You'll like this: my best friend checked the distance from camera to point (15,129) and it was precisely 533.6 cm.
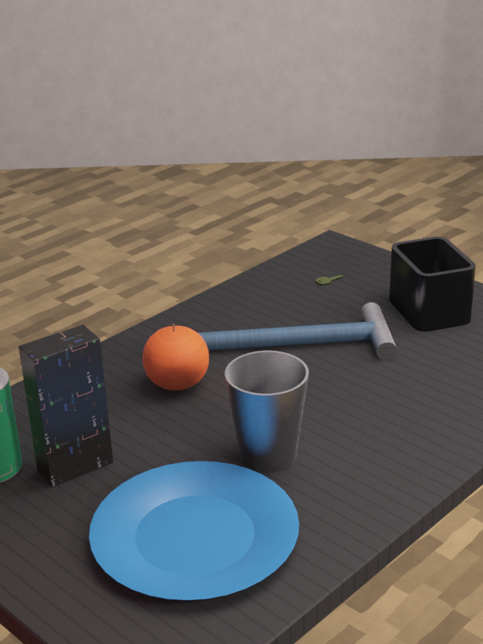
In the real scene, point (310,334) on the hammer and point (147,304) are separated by 231.2 cm, point to point.
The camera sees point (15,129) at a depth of 533.6 cm.
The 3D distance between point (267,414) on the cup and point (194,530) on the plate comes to 19.2 cm.
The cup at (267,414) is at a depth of 148.3 cm.
